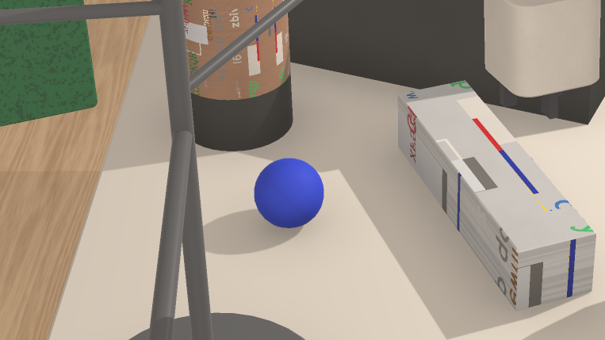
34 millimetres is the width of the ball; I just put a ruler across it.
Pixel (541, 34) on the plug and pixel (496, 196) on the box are 223 millimetres apart.
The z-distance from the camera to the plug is 464 millimetres.
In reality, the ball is 34 millimetres wide.
